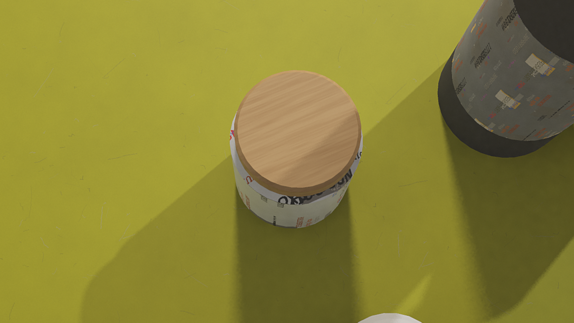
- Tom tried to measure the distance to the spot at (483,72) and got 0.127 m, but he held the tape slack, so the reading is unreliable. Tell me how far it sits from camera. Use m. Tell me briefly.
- 0.42m, roughly.
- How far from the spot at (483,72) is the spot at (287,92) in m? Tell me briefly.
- Estimated: 0.112m.
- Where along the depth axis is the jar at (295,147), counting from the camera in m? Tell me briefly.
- Close to 0.393m.
